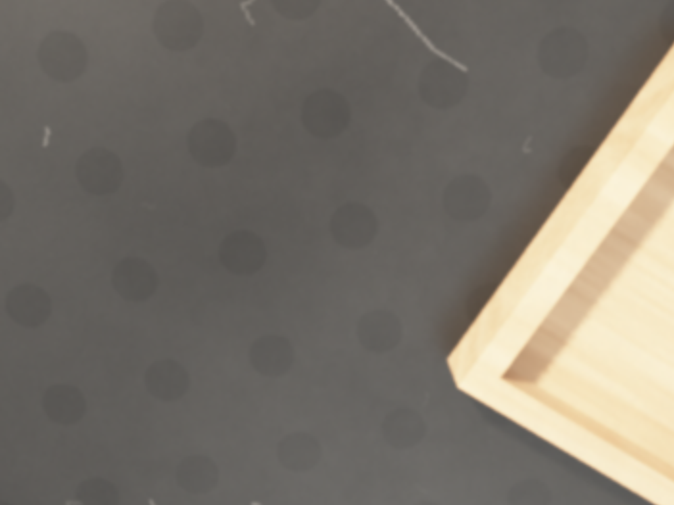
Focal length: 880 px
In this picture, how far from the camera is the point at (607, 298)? 240 mm
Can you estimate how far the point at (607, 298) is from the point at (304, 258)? 82 mm
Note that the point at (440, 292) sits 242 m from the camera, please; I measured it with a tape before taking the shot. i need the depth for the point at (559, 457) 256 mm
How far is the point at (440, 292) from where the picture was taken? Roughly 242 mm. The 242 m figure must have the wrong number or unit.
